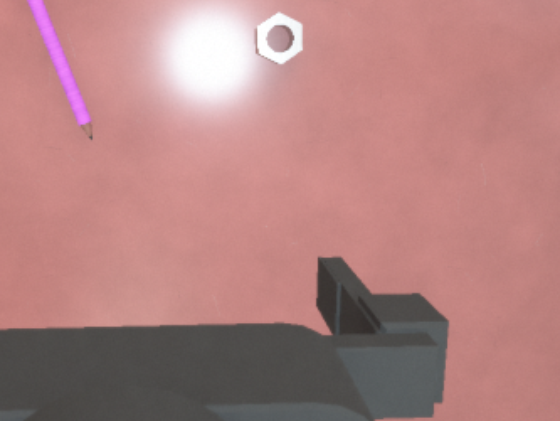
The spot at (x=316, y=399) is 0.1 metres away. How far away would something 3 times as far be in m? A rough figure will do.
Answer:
0.3
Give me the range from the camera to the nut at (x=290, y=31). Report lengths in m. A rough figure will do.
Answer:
0.31
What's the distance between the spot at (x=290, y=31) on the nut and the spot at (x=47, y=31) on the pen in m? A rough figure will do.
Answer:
0.17
